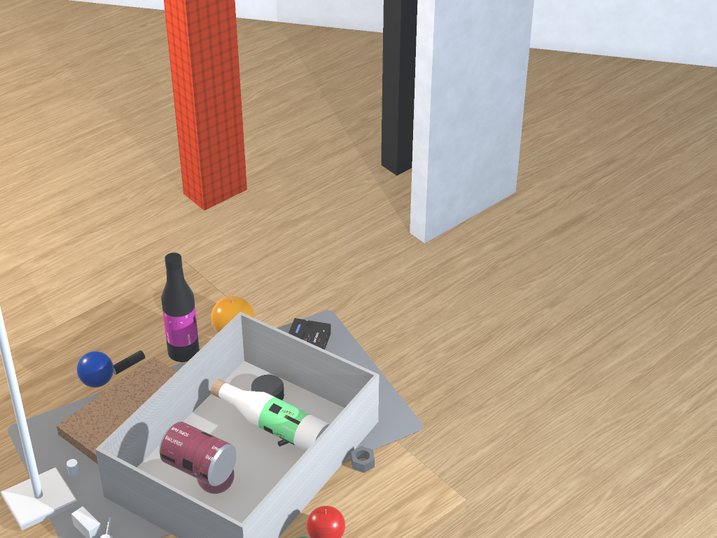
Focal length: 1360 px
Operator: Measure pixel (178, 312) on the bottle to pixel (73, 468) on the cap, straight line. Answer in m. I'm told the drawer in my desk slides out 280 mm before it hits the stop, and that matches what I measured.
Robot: Measured in 3D, the distance from pixel (178, 312) on the bottle to pixel (73, 468) on the cap is 0.34 metres.
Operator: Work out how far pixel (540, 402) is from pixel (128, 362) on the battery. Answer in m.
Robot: Pixel (128, 362) on the battery and pixel (540, 402) are 1.19 metres apart.
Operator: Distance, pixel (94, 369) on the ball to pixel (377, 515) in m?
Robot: Measured in 3D, the distance from pixel (94, 369) on the ball to pixel (377, 515) is 0.59 metres.
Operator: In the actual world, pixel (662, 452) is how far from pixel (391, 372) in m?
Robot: The straight-line distance between pixel (662, 452) and pixel (391, 372) is 0.69 metres.
